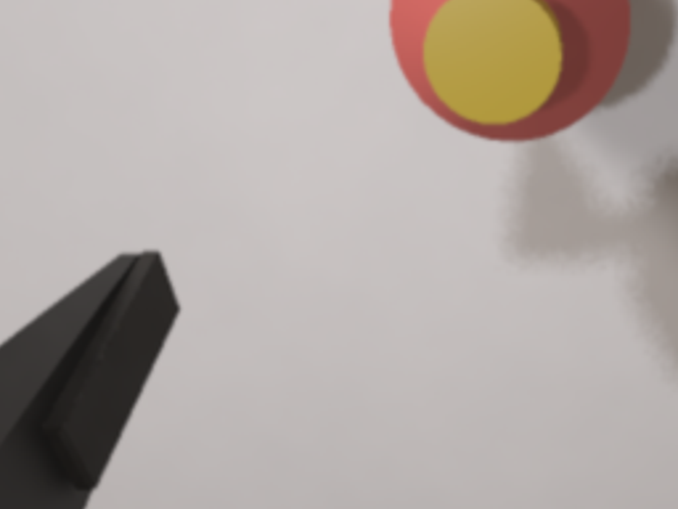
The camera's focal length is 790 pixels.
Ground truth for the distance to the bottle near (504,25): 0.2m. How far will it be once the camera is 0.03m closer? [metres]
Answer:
It works out to 0.17m.
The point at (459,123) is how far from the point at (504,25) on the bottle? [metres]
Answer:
A string stretched from the point at (504,25) on the bottle to the point at (459,123) would measure 0.067m.
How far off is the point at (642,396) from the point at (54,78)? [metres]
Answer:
Going straight from the point at (54,78) to the point at (642,396) covers 0.363m.
